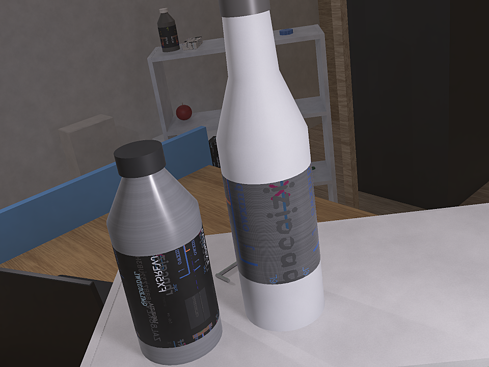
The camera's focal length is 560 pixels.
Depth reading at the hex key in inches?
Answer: 19 in.
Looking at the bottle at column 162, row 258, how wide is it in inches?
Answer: 2 in.
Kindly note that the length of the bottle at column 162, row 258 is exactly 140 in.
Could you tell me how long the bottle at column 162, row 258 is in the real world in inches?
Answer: 140 in can't be right. It looks like about 6 in.
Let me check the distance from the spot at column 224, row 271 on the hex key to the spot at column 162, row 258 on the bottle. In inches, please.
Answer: 5 in.
